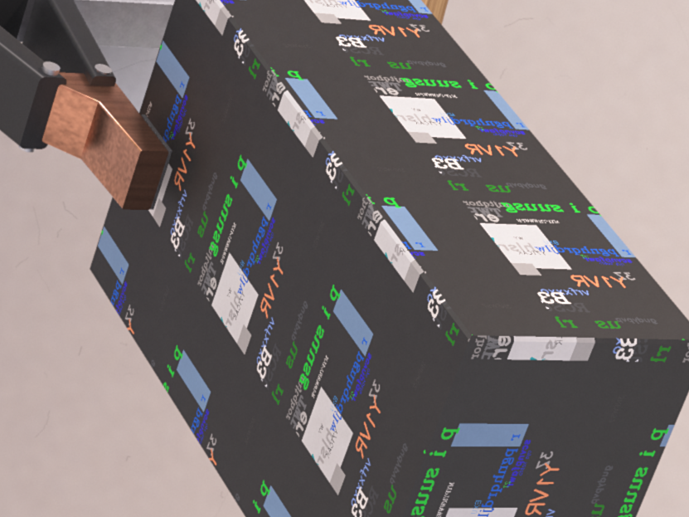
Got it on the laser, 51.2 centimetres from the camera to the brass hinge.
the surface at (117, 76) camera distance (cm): 97.8
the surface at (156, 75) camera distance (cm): 90.6
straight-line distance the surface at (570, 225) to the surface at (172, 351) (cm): 12.1
